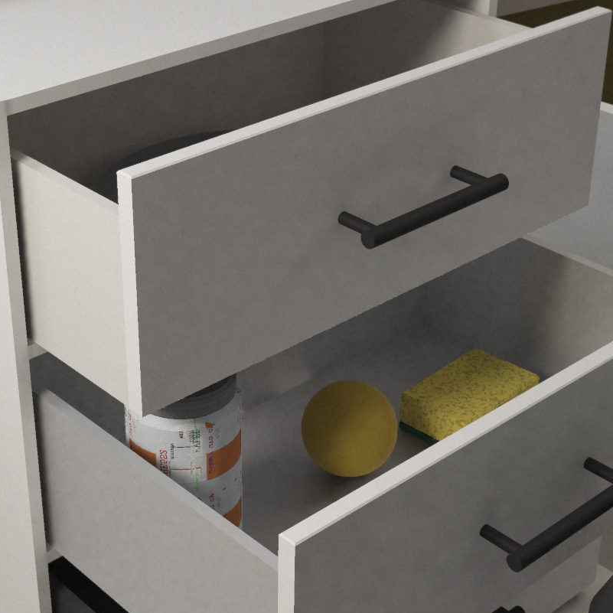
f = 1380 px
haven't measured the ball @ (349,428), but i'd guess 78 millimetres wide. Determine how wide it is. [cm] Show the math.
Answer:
Depth: about 94.2 cm
Edges: (301, 424), (396, 431)
Size in pixels = sqrt((396 - 301)^2 + (431 - 424)^2) = 95 px
True size = depth * size in pixels / focal length = 94.2 * 95 / 1380 = 6.5 cm
